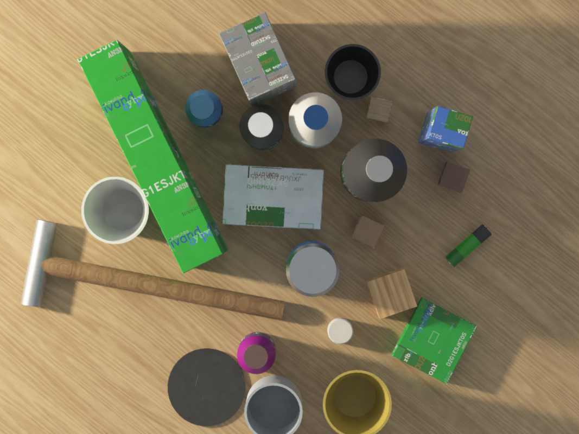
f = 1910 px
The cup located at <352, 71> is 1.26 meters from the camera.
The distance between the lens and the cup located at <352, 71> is 1.26 meters.
